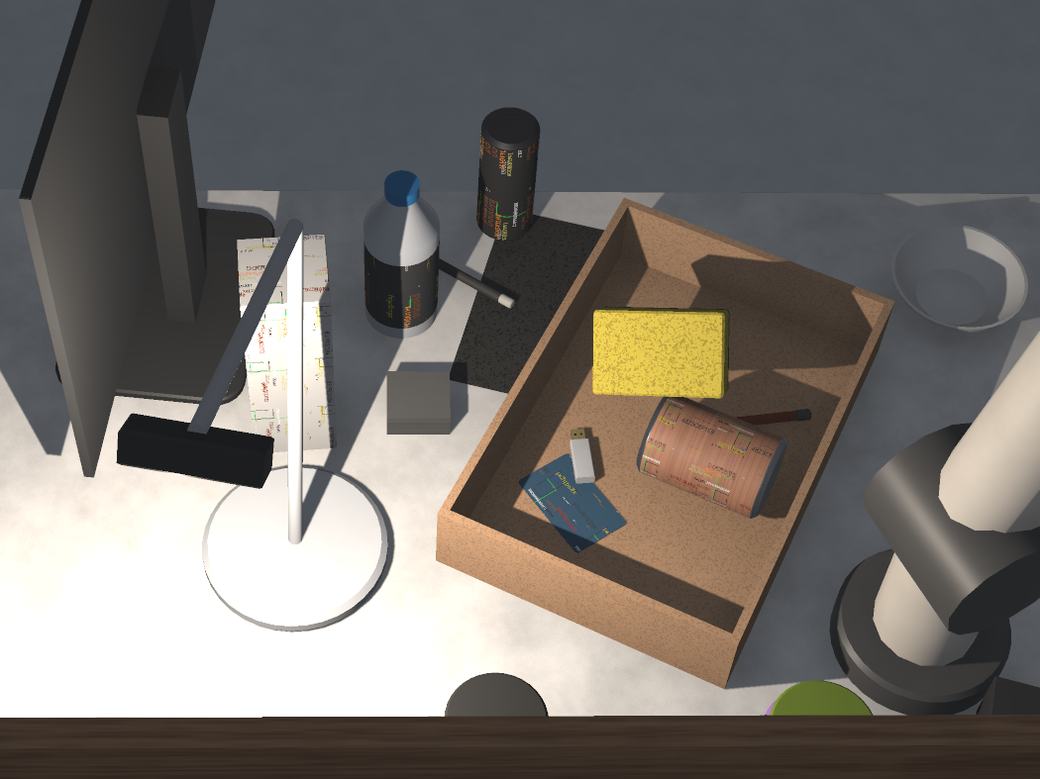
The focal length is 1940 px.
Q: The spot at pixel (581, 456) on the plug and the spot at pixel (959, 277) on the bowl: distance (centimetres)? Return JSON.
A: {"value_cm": 42}
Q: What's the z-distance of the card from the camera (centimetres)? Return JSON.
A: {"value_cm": 165}
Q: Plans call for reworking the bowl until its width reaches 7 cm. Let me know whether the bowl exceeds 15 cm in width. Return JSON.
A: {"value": false}
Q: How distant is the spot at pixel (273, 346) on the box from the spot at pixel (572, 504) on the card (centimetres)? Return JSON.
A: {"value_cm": 30}
